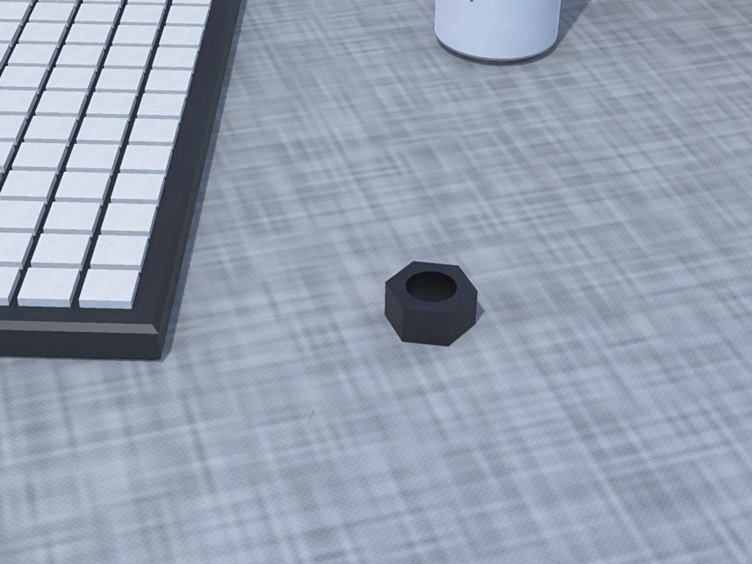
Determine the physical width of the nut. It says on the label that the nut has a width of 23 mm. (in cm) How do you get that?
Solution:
Actual size ≈ 2.3 cm (from the question)
There's nothing to calculate: the width is 2.3 cm.
